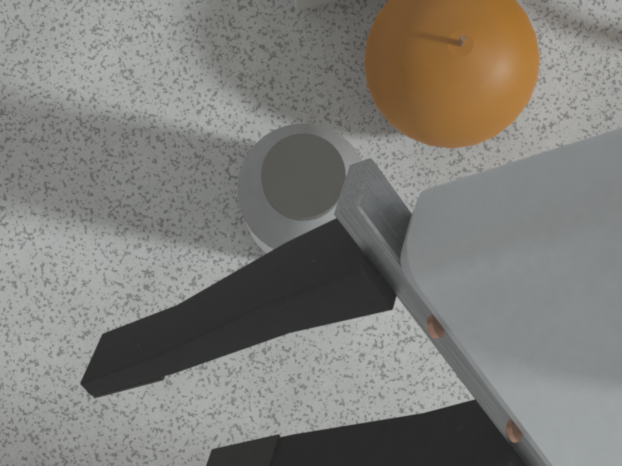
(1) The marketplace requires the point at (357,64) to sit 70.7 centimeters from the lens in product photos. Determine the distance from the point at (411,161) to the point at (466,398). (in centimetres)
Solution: 10.7 centimeters.
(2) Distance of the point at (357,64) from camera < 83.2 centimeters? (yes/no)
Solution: Yes.
